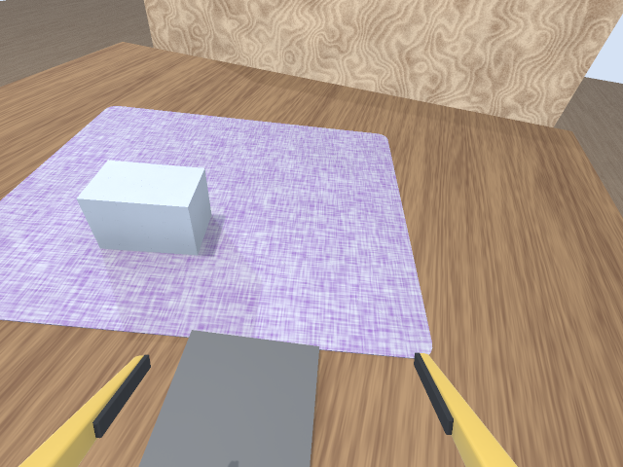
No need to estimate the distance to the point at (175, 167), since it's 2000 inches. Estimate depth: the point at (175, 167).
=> I think there's been a mix-up: it looks like 11 inches, not 2000 inches.
